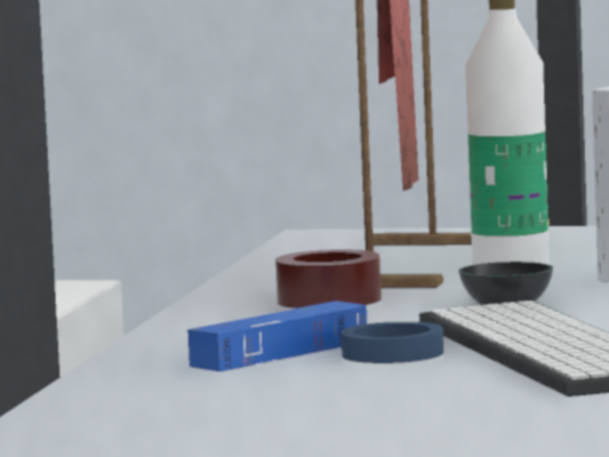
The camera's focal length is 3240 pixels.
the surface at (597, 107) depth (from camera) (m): 3.55
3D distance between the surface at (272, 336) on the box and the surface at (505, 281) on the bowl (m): 0.33
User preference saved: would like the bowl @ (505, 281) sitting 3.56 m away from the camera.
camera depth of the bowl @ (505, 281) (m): 3.39
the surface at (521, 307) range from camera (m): 3.33
